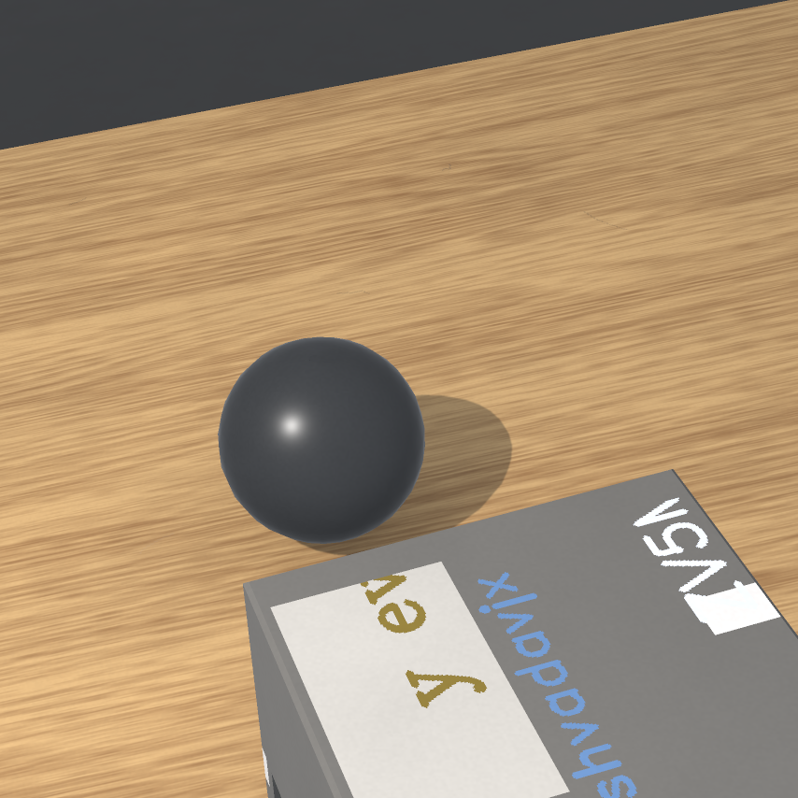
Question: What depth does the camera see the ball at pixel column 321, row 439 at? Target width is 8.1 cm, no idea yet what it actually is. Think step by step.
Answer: True size ~ 4.2 cm
Opposite edges: (219, 440), (424, 440)
Apparent size = 424 - 219 = 205 px
Focal length ~ 1880 px
Depth = focal length * true size / apparent size = 1880 * 4.2 / 205 = 38.5 cm
